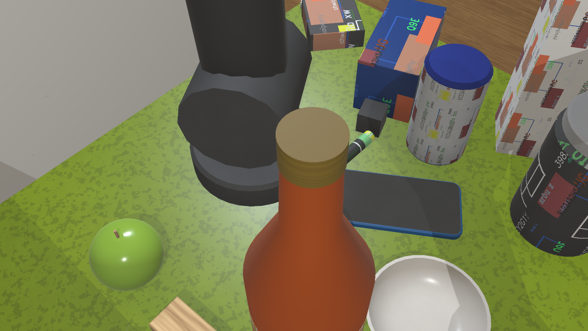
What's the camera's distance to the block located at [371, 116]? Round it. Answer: 59 cm
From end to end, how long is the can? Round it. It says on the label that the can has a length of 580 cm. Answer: Roughly 13 cm. The 580 cm figure must have the wrong number or unit.
